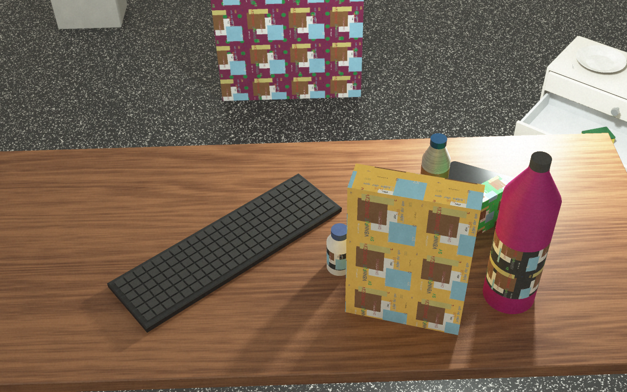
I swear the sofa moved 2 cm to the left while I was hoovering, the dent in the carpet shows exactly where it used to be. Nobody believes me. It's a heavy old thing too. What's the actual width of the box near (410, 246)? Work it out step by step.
Depth ≈ 119.2 cm
Edge pixels: (346, 239), (471, 259)
Span in pixels = √((471 − 346)² + (259 − 239)²) = 127 px
Focal length ≈ 790 px
Actual span = depth × span in pixels ÷ focal length = 119.2 × 127 ÷ 790 = 19.2 cm
